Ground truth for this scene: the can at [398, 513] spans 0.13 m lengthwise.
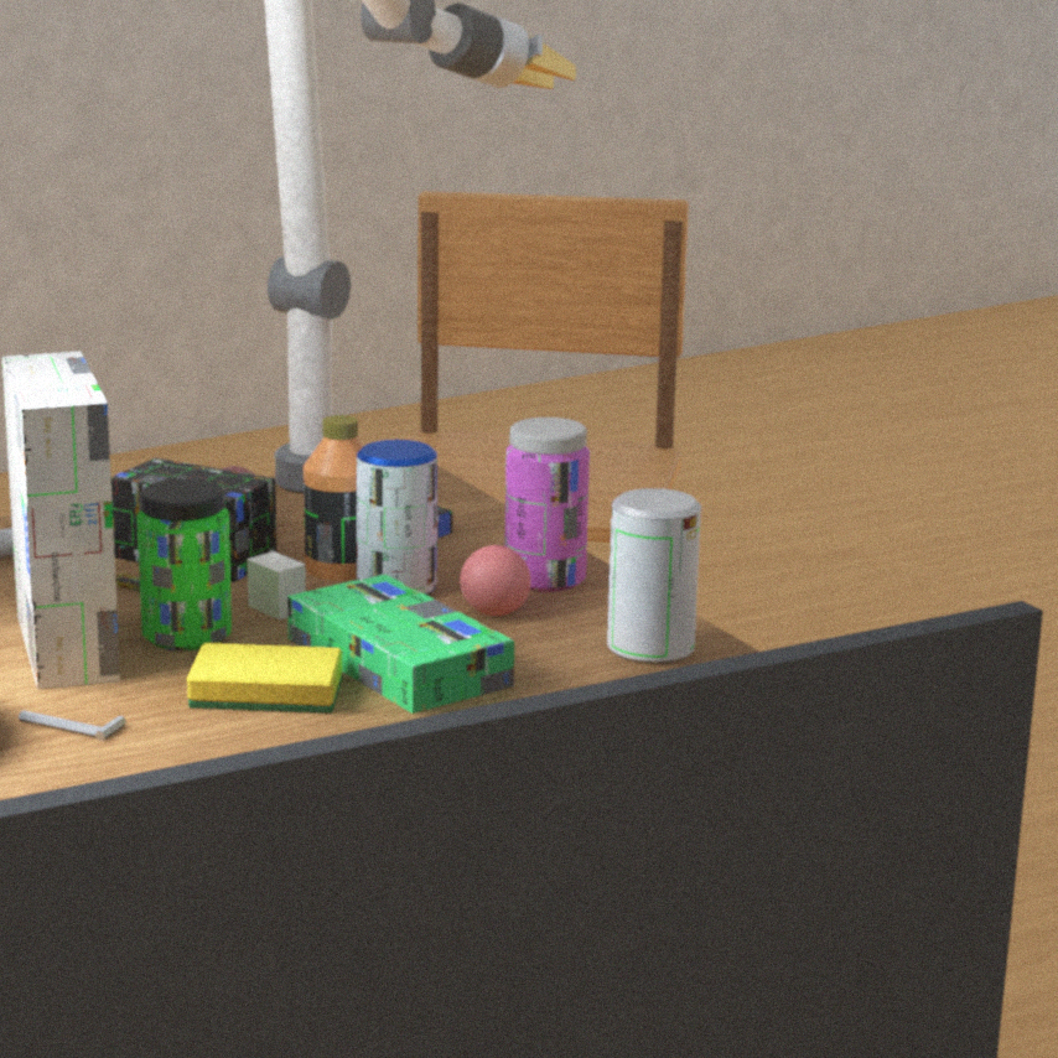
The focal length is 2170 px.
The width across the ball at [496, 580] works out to 0.06 m.
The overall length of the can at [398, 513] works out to 0.13 m.
